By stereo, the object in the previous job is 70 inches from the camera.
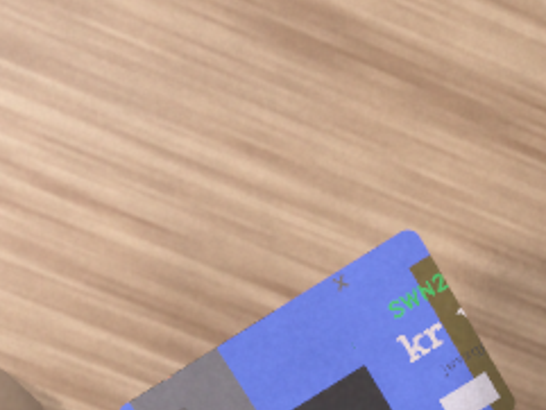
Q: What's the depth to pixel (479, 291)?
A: 6.4 inches
